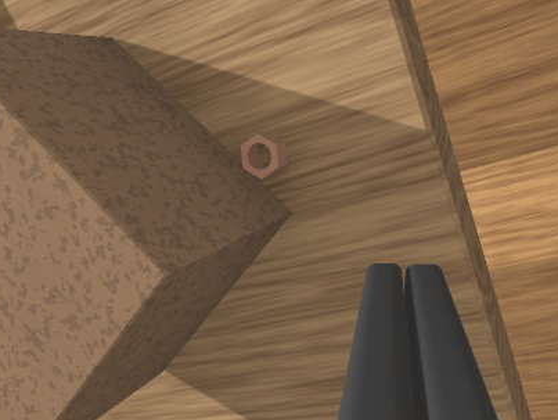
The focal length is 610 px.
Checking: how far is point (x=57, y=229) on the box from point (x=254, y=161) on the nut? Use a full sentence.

The straight-line distance between point (x=57, y=229) on the box and point (x=254, y=161) on the nut is 8.5 cm.

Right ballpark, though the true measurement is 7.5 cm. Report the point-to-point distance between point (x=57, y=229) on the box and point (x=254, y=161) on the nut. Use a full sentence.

Between point (x=57, y=229) on the box and point (x=254, y=161) on the nut, the distance is 7.5 cm.

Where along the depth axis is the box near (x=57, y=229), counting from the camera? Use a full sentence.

Measured from the camera, the box near (x=57, y=229) is 17.1 cm away.

